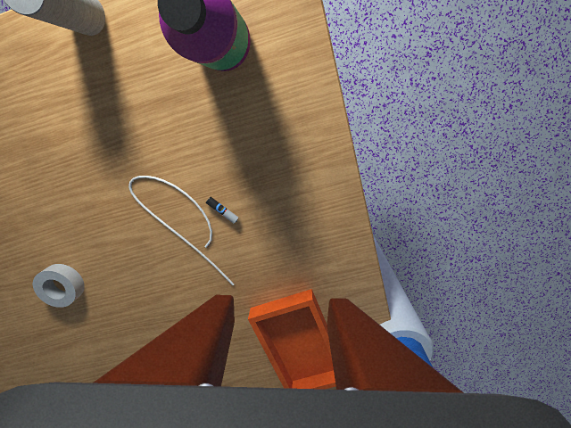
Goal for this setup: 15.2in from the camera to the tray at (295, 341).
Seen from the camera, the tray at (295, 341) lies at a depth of 18in.
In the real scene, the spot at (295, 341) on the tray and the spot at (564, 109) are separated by 40.7in, point to point.
